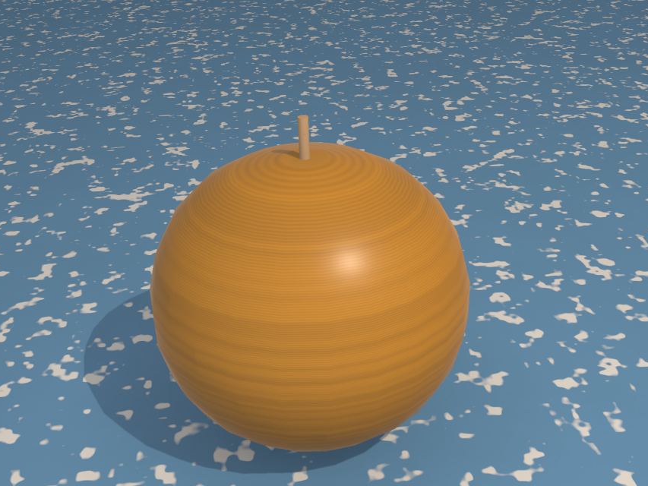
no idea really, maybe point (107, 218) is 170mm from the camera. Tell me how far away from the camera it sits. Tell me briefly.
The depth is 348mm.
